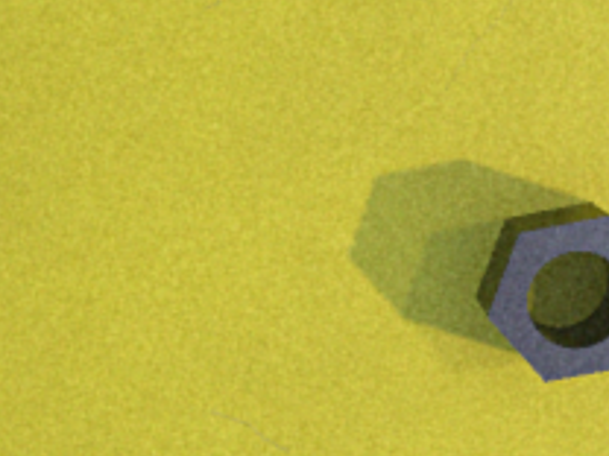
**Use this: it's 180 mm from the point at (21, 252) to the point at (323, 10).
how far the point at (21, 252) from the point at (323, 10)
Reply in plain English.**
It comes to 180 mm.

